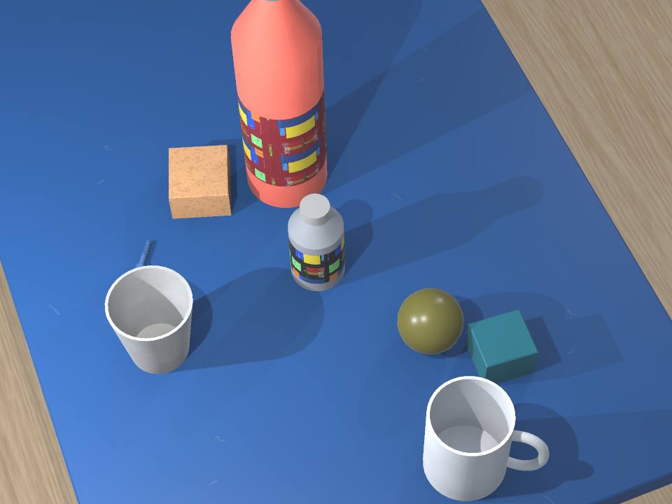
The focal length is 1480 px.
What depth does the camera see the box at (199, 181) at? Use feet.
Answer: approx. 5.2 feet
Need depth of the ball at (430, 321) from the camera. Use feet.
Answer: approx. 4.8 feet
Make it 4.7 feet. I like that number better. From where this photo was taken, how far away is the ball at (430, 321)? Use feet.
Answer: approx. 4.8 feet
